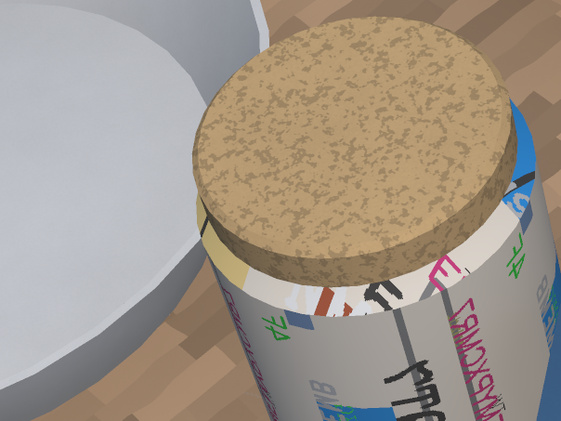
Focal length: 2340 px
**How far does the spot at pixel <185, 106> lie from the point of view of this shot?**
About 30 in

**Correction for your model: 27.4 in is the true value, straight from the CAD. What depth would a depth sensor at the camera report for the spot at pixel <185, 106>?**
27.4 in

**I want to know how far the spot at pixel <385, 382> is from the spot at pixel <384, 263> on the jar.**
About 1.5 in

